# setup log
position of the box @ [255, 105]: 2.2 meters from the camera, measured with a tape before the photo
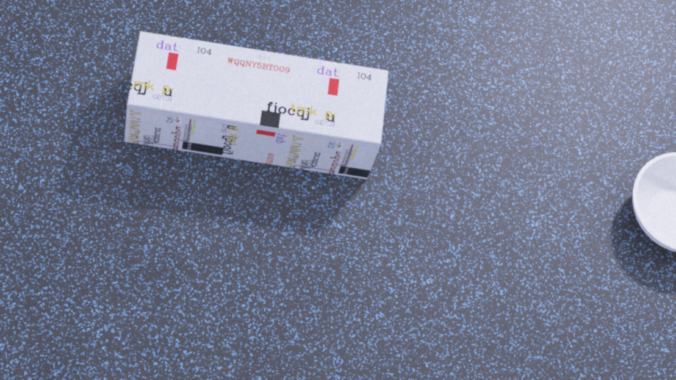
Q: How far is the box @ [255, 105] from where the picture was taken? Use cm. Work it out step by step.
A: Depth = 220.0 cm (your figure)
Answer: 220.0 cm
